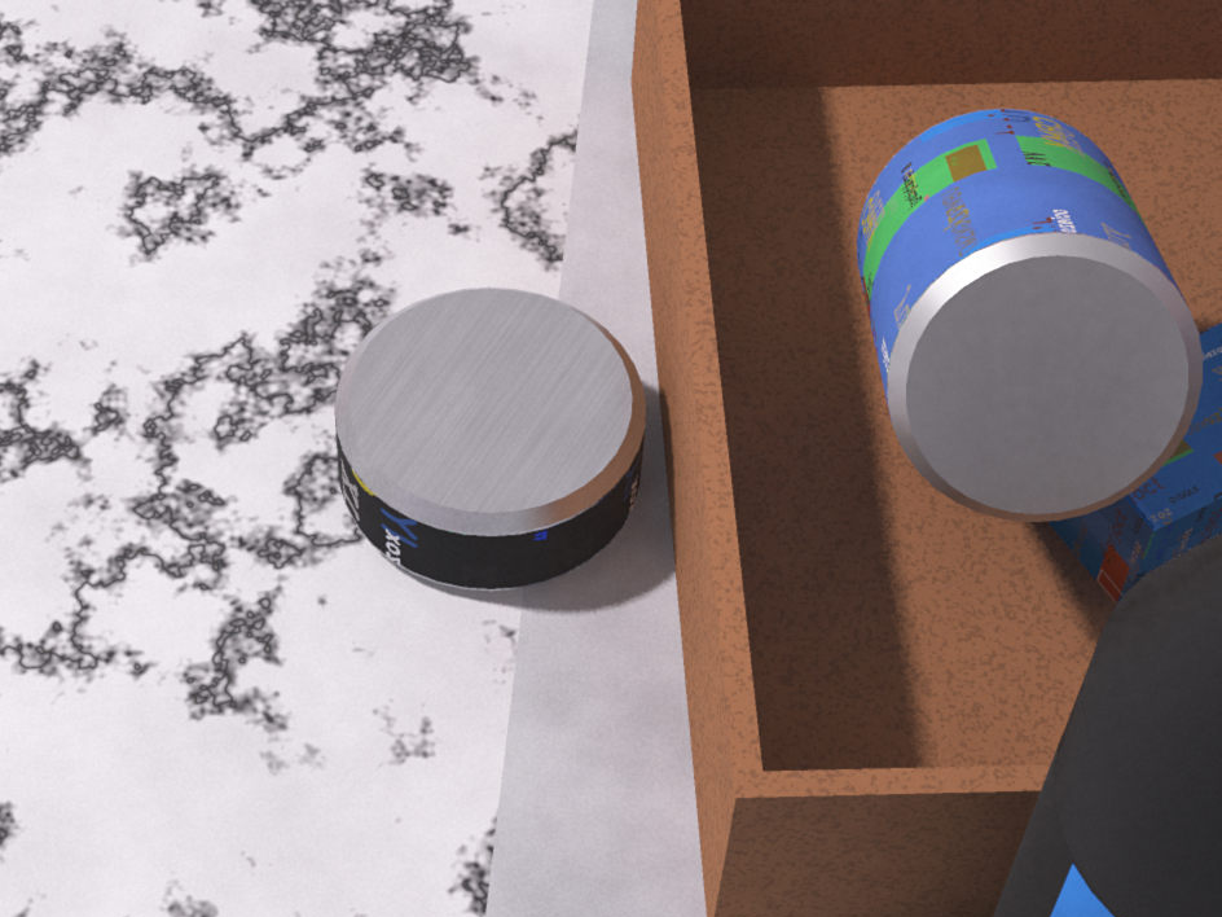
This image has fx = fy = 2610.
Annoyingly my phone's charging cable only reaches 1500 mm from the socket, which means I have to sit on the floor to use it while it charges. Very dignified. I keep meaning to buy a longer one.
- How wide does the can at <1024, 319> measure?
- about 71 mm
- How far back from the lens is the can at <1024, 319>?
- about 610 mm
